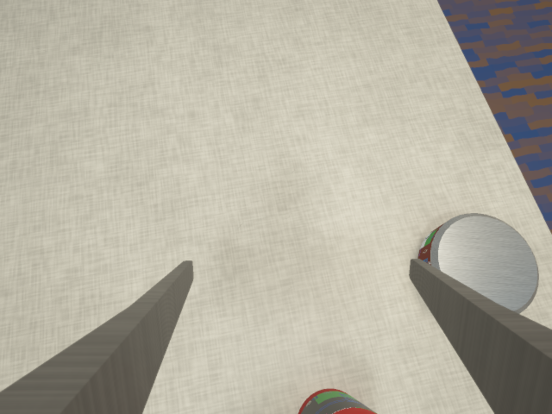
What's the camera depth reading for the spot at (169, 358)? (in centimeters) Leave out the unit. 28.1
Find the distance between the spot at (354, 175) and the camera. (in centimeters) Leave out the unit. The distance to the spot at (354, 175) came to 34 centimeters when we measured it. 34
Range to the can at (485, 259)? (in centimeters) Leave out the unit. 27.8
